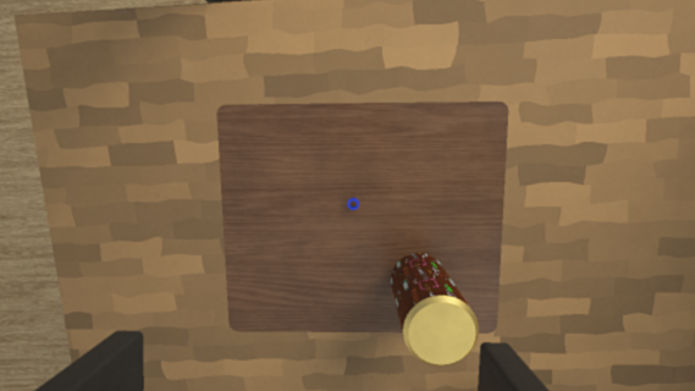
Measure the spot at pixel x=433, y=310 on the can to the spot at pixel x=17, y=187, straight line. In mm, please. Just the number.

1752

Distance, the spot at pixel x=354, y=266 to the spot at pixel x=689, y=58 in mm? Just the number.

439

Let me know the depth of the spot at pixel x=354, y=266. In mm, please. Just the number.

423

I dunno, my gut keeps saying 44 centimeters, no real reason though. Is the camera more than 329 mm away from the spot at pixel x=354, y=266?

yes

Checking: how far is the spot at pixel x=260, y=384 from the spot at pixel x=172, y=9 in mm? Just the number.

465

